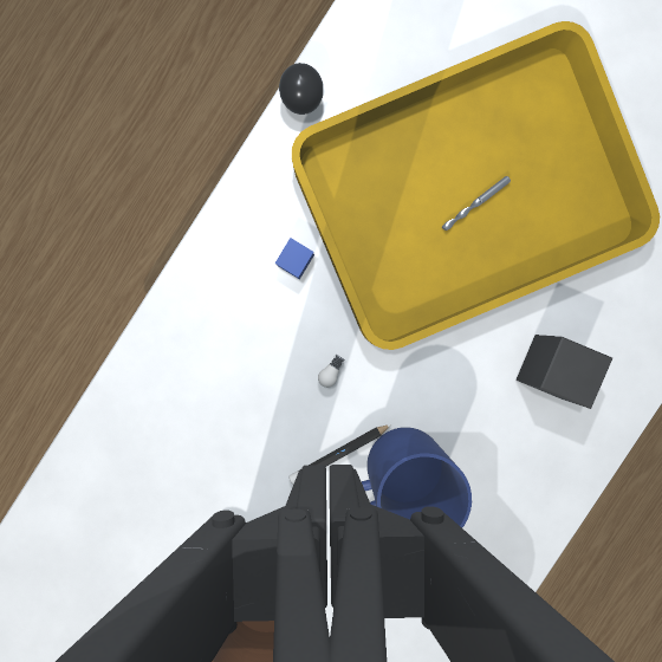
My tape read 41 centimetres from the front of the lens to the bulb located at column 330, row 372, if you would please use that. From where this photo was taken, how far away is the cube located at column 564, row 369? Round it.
about 38 centimetres
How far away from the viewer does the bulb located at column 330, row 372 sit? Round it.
41 centimetres
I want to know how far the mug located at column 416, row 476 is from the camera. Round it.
about 43 centimetres
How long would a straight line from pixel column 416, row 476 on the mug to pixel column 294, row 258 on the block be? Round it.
about 26 centimetres
